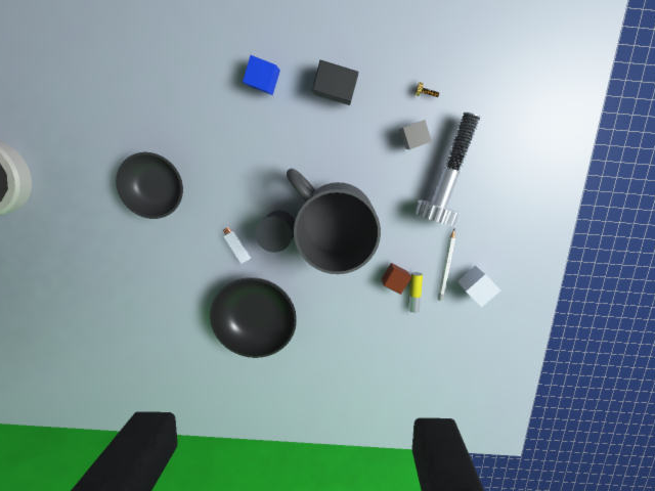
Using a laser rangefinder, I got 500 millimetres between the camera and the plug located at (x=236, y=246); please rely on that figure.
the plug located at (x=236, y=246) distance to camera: 500 millimetres
